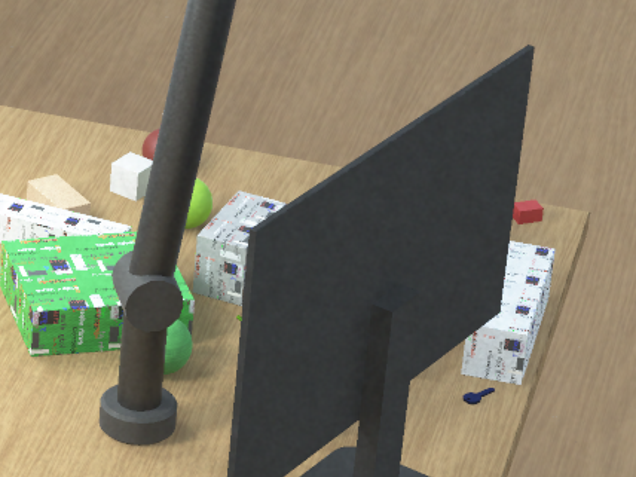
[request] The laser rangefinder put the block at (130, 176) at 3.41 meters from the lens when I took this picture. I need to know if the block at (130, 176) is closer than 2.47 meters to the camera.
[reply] Nope
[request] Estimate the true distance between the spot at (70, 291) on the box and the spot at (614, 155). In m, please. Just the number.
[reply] 1.73
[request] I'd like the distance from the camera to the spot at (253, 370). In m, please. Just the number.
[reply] 2.76
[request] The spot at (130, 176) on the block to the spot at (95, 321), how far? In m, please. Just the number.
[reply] 0.27
